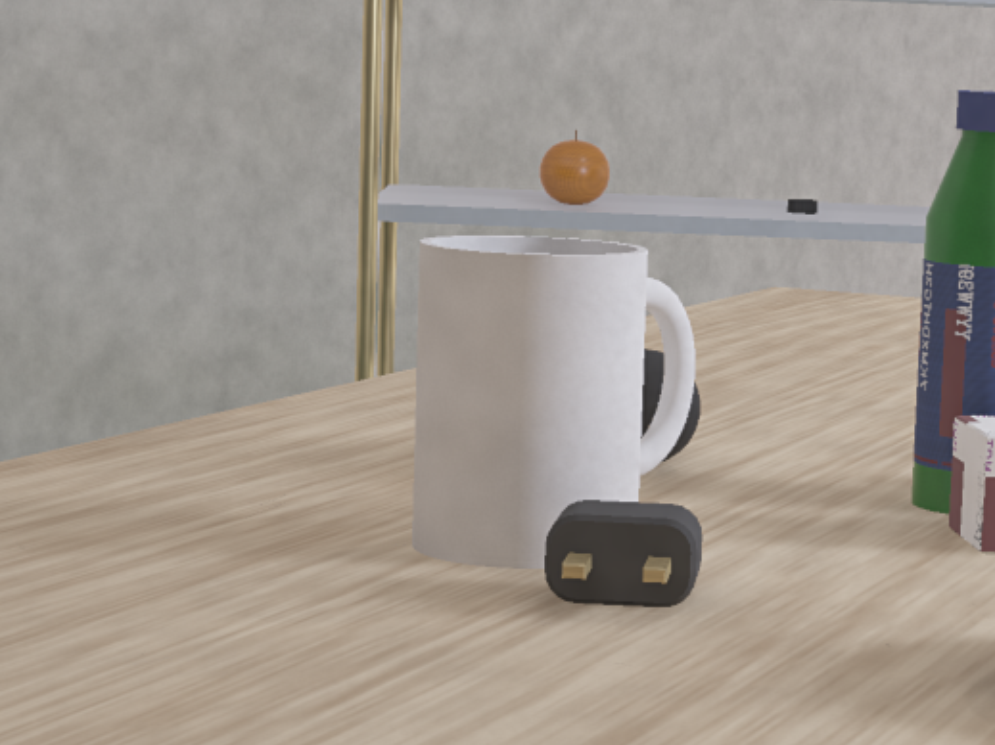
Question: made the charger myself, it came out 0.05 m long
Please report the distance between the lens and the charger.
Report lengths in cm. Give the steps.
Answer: True size = 5.0 cm (given)
Endpoints: (545, 549), (700, 557)
Size in the image = sqrt((700 - 545)^2 + (557 - 549)^2) = 155 px
Focal length ≈ 2760 px
Depth = focal length * true size / size in the image = 2760 * 5.0 / 155 = 89.0 cm
